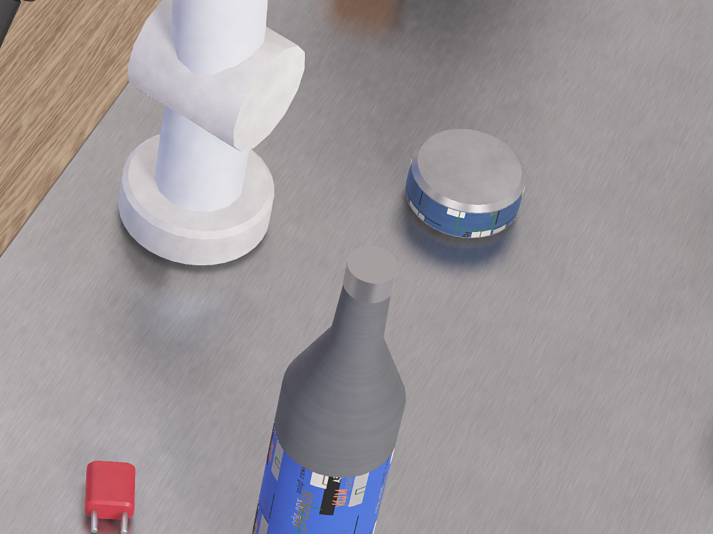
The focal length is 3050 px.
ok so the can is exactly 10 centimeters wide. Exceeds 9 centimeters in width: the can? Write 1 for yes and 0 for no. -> 1
